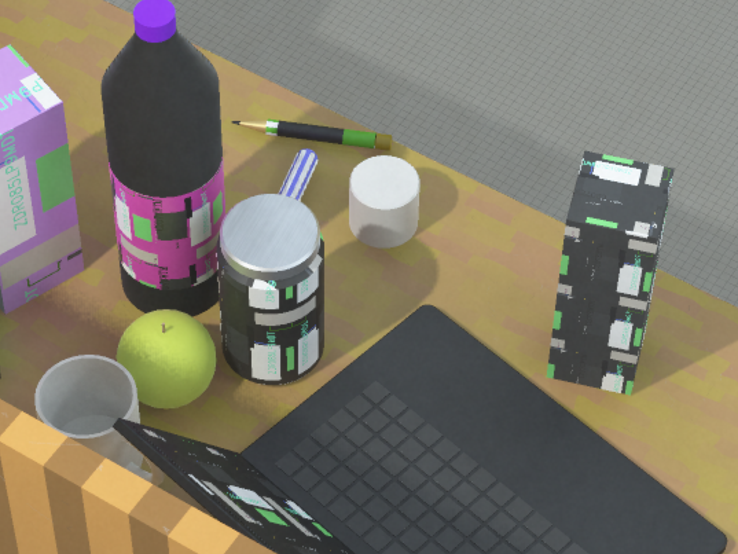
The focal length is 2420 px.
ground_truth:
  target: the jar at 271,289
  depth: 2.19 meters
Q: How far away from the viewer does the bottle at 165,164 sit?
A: It's 2.18 meters away.
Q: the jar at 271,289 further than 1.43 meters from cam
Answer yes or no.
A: Yes
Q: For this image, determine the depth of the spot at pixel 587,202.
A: It's 2.15 meters away.
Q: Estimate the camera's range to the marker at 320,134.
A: That's 2.49 meters.
